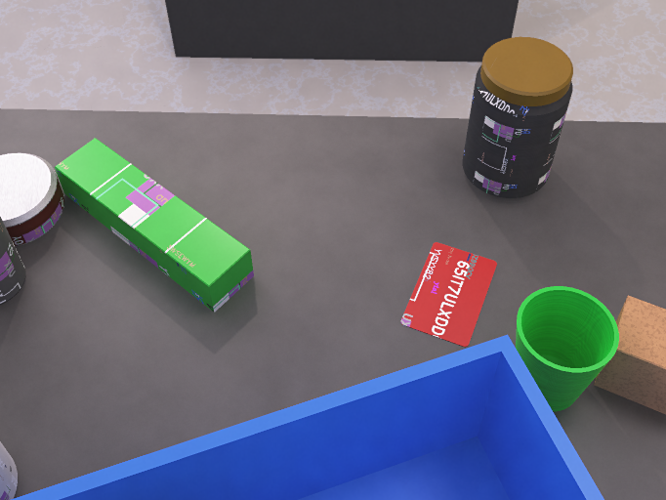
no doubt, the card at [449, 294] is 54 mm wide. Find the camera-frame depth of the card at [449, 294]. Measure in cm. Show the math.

Actual span ~ 5.4 cm (given)
Edges: (417, 281), (482, 305)
Apparent span = sqrt((482 - 417)**2 + (305 - 281)**2) = 69 px
Focal length ~ 840 px
Depth = focal length * actual span / apparent span = 840 * 5.4 / 69 = 65.7 cm
